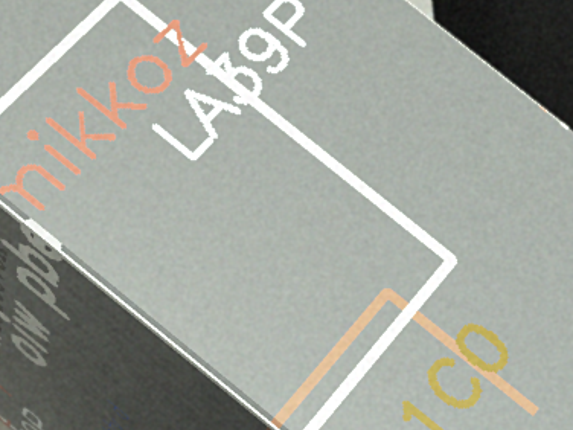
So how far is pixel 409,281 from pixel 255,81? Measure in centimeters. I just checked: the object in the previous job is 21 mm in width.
3.6

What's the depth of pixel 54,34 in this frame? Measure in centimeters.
24.7

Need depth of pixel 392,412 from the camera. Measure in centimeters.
23.4

